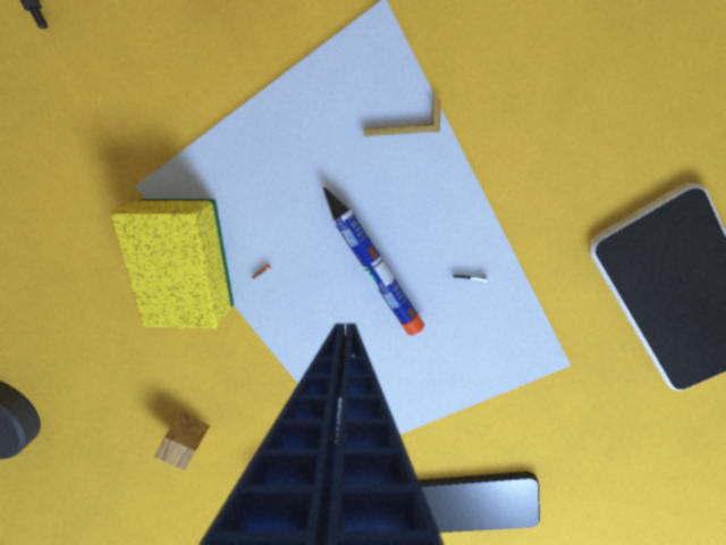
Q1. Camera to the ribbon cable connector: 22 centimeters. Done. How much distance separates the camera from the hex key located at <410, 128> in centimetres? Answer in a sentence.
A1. The camera depth at the hex key located at <410, 128> is 24.8 centimeters.

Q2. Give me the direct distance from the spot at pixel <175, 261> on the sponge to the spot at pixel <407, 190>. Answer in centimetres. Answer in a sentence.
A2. The direct distance between the spot at pixel <175, 261> on the sponge and the spot at pixel <407, 190> works out to 16.6 centimeters.

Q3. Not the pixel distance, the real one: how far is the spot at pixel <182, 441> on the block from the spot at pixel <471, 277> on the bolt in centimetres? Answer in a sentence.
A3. Measured in 3D, the distance from the spot at pixel <182, 441> on the block to the spot at pixel <471, 277> on the bolt is 29 centimeters.

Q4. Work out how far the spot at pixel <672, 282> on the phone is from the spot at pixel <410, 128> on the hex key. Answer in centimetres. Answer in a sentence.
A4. Measured point to point, the spot at pixel <672, 282> on the phone and the spot at pixel <410, 128> on the hex key are 21.6 centimeters apart.

